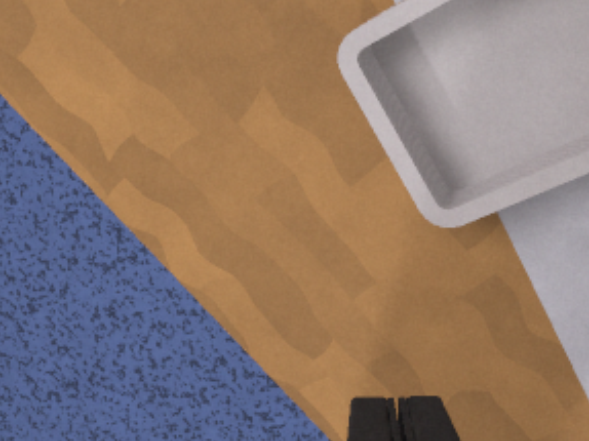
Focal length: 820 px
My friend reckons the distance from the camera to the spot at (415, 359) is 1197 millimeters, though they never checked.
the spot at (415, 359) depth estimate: 386 millimeters
